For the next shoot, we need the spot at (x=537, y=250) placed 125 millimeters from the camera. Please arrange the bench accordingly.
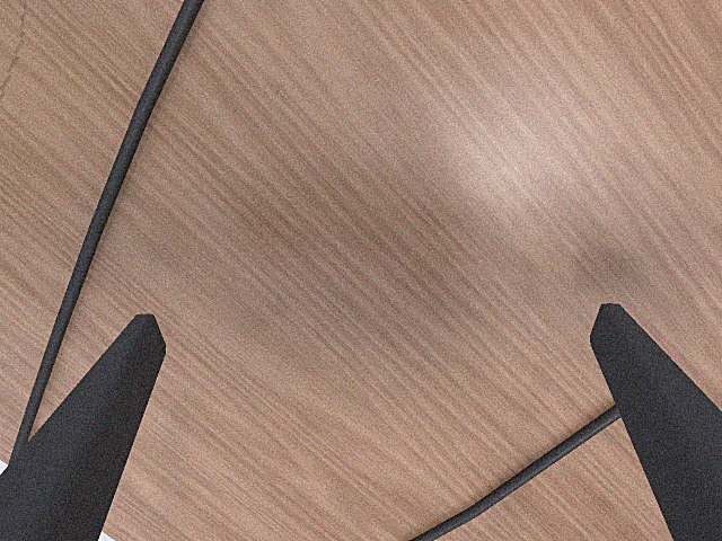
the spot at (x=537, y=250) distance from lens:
117 millimeters
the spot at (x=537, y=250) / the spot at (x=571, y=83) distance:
35 millimeters
